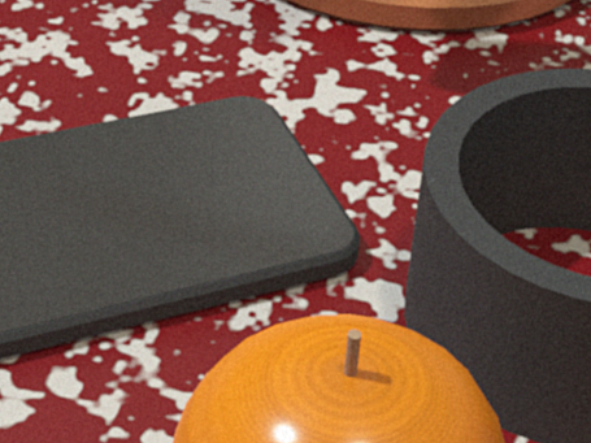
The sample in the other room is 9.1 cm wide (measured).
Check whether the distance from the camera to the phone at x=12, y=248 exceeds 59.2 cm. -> no
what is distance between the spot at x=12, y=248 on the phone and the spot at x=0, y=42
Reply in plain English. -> Going straight from the spot at x=12, y=248 on the phone to the spot at x=0, y=42 covers 10.8 cm.
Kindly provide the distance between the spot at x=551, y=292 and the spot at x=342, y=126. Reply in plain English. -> A string stretched from the spot at x=551, y=292 to the spot at x=342, y=126 would measure 13.7 cm.
